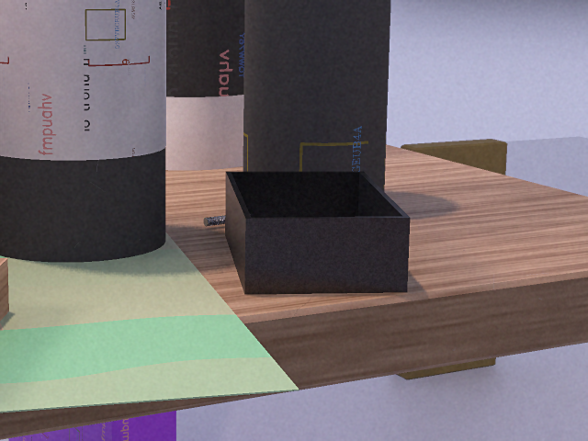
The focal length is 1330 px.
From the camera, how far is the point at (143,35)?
About 20.2 inches.

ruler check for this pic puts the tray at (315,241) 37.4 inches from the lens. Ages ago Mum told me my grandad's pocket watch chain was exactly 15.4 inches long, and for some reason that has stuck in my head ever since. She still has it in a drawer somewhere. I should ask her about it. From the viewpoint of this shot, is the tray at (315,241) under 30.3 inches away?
No.

